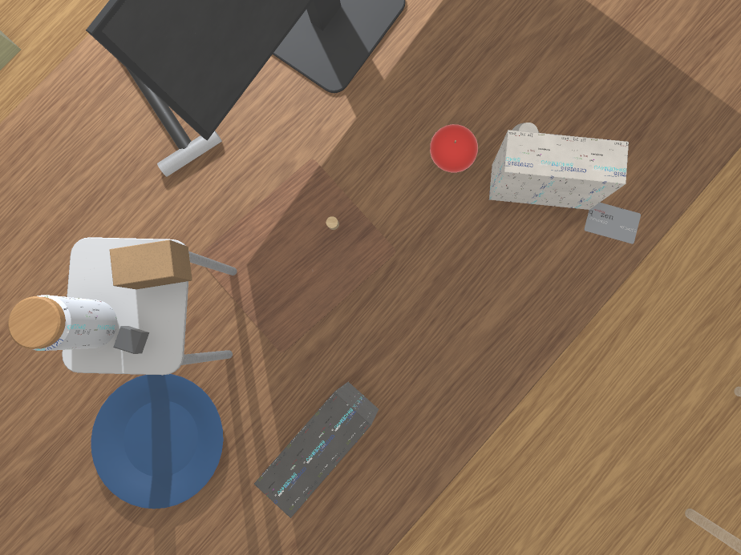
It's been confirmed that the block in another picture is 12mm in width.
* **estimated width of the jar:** 58mm
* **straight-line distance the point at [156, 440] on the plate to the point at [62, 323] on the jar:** 458mm
